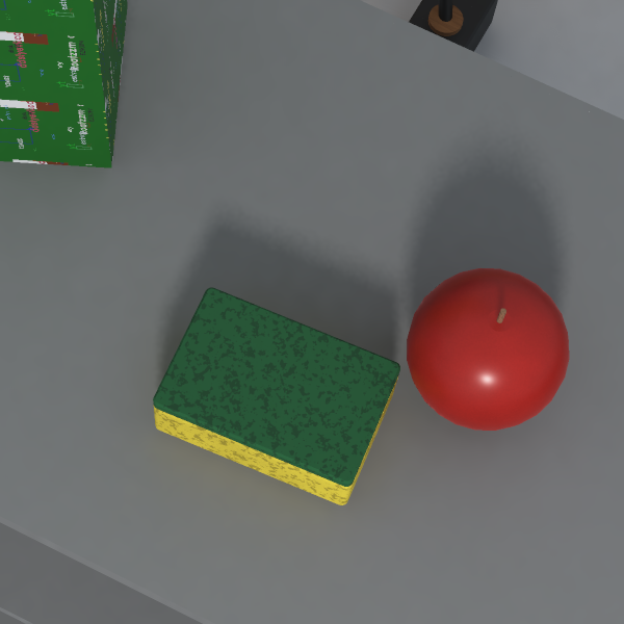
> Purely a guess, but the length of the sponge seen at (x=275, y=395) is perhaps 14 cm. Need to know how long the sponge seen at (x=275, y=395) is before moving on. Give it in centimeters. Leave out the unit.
9.2
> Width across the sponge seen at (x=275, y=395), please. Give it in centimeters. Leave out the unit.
6.6
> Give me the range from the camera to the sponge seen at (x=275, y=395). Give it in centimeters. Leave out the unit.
70.9
